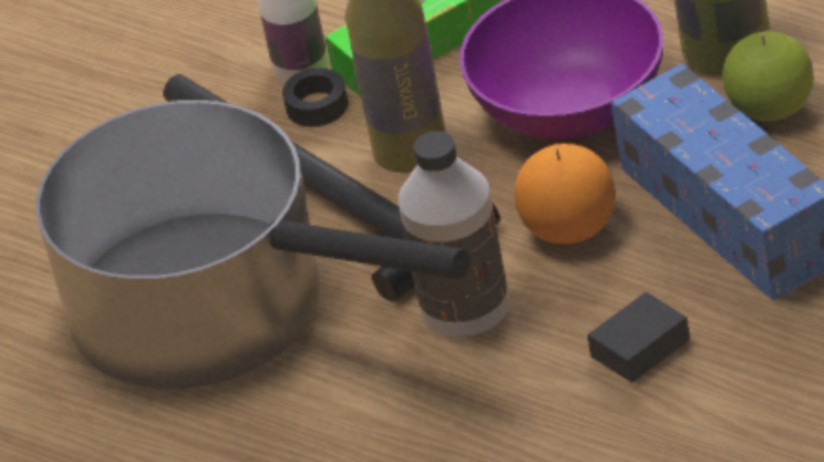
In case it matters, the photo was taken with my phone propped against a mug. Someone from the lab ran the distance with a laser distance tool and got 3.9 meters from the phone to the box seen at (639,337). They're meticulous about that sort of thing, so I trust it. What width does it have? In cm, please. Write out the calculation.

Distance from the camera ~ 390.0 cm (from the question)
Edge pixels: (602, 364), (673, 311)
Size in pixels = sqrt((673 - 602)**2 + (364 - 311)**2) = 89 px
Focal length ~ 5280 px
Physical size = distance from the camera * size in pixels / focal length = 390.0 * 89 / 5280 = 6.6 cm
